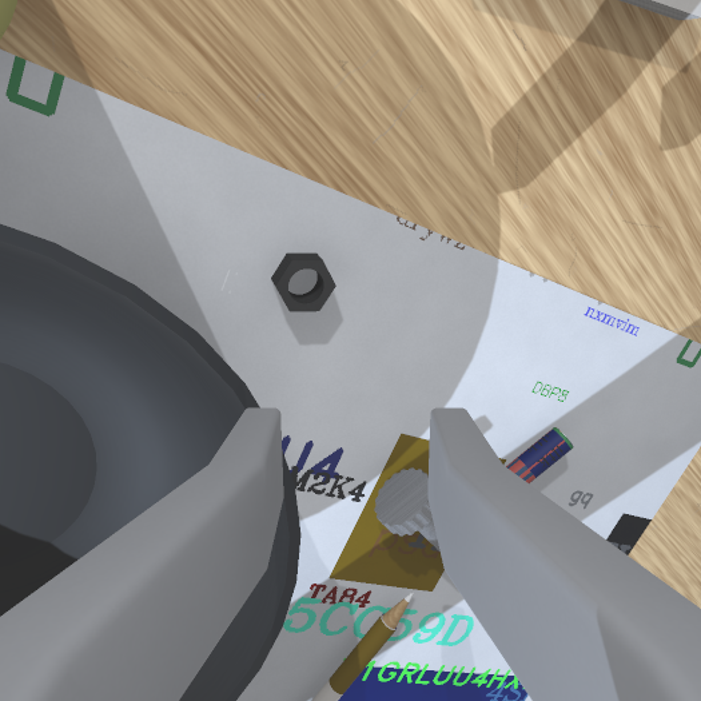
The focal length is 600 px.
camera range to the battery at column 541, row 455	23.4 cm
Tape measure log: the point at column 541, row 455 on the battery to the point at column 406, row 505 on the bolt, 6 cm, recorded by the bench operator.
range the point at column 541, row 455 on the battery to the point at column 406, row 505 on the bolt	6 cm
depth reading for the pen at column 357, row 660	25.6 cm
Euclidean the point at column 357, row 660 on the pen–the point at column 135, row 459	13.7 cm
